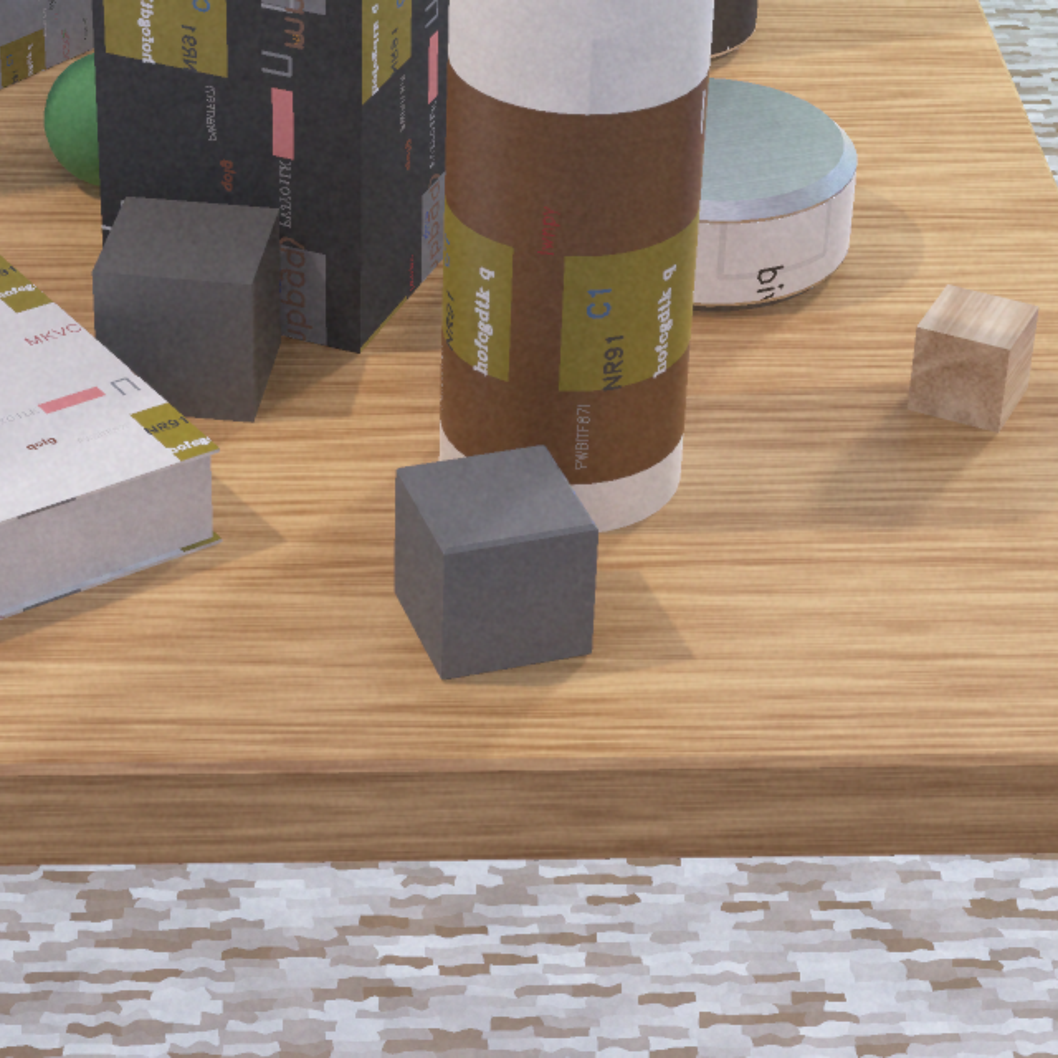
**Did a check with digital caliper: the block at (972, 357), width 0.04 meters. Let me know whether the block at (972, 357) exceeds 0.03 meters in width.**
Yes

